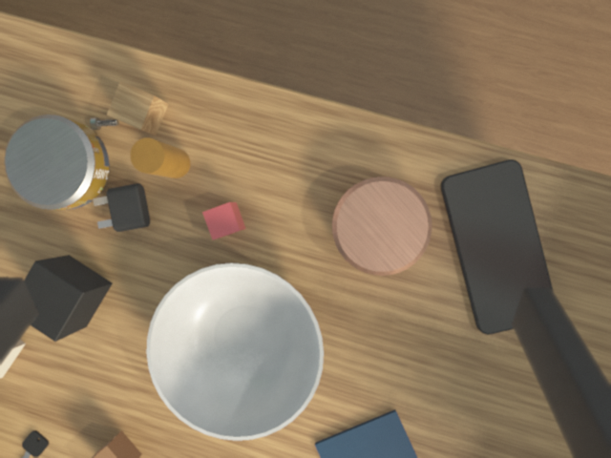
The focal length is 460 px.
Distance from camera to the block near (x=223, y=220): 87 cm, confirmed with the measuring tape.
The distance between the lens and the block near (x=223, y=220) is 87 cm.
